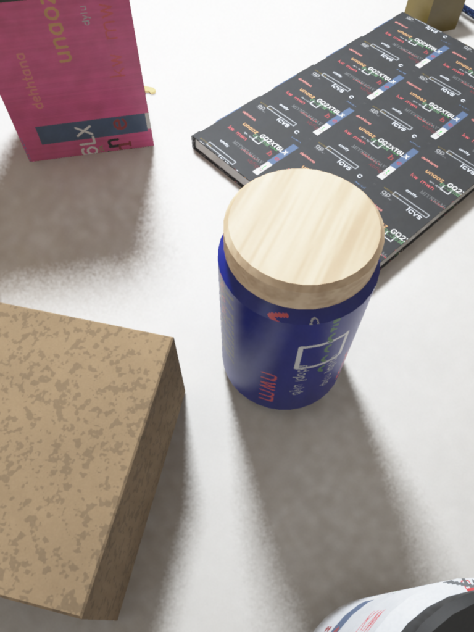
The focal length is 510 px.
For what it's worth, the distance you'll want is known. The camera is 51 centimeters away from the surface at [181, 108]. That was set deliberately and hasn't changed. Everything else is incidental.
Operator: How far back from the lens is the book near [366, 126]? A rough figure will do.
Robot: 47 centimeters.
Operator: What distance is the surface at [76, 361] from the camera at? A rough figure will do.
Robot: 28 centimeters.
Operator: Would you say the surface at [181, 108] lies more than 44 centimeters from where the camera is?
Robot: Yes.
